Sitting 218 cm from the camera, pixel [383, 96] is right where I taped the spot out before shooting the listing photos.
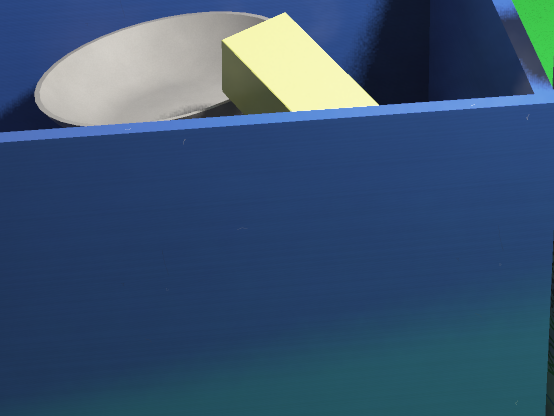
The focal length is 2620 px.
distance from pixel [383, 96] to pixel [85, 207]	50 cm
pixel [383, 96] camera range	218 cm
